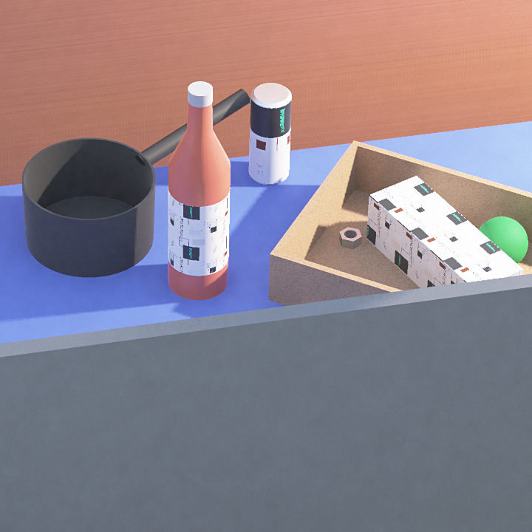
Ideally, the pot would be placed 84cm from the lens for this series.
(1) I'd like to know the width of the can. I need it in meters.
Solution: Approximately 0.05 m
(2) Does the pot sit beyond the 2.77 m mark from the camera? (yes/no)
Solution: Yes
